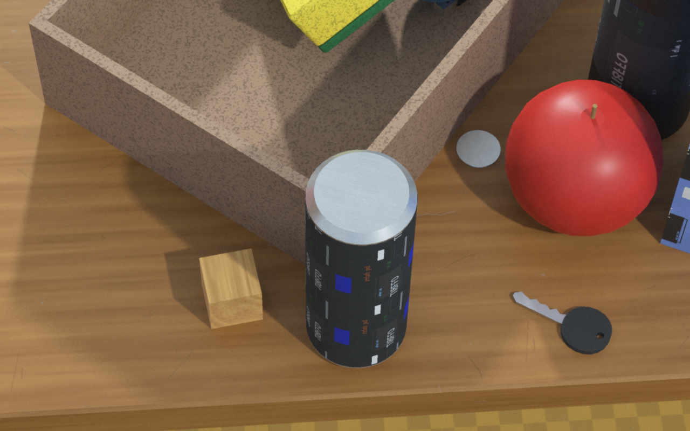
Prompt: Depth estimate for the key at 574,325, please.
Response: roughly 102.5 centimetres

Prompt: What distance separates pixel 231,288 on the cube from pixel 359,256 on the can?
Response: roughly 11.6 centimetres

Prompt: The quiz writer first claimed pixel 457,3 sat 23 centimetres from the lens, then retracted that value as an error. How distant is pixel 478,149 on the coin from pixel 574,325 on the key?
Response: roughly 12.1 centimetres

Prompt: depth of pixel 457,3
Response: roughly 113.1 centimetres

